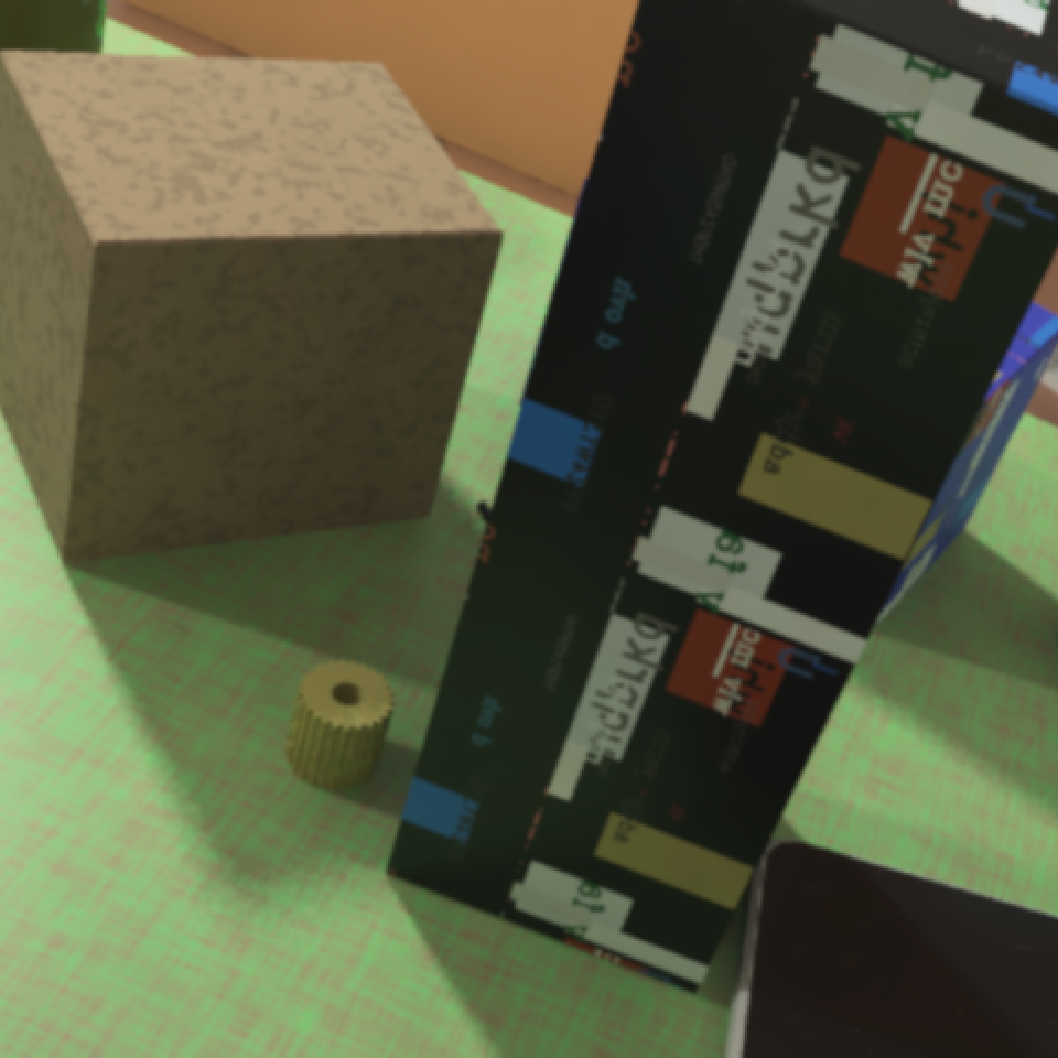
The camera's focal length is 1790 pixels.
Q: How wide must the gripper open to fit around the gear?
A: around 20 mm
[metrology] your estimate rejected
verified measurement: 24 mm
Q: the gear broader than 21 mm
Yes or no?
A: yes
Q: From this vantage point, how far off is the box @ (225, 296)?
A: around 479 mm
